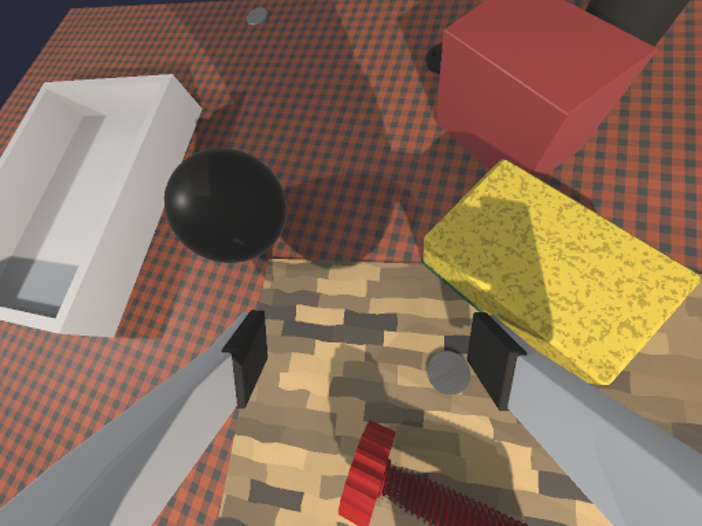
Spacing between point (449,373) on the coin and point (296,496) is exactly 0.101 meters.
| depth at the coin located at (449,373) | 0.154 meters |
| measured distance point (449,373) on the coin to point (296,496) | 0.101 meters |
